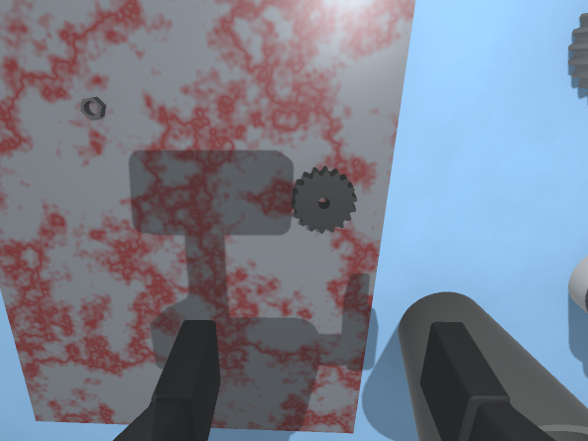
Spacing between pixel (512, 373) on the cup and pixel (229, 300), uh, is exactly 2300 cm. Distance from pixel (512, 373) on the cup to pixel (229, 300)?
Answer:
That 2300 cm doesn't fit this picture. I'd estimate 15.2 cm.
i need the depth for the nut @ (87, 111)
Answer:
19.3 cm
